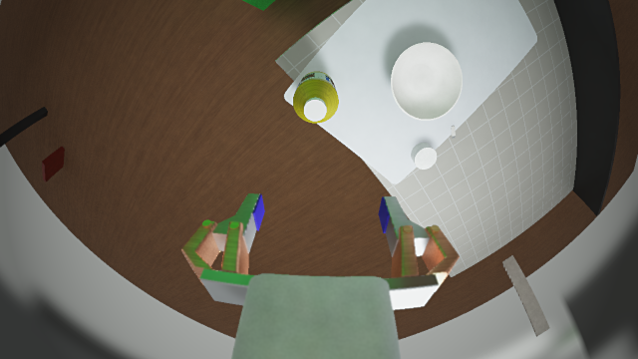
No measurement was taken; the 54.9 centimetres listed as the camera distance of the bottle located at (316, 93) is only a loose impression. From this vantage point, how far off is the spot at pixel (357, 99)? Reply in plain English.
The camera is 43.1 centimetres from the spot at pixel (357, 99).
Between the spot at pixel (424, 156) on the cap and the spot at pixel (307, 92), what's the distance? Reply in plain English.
Roughly 30.4 centimetres.
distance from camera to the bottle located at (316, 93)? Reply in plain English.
I'd say 30.3 centimetres.
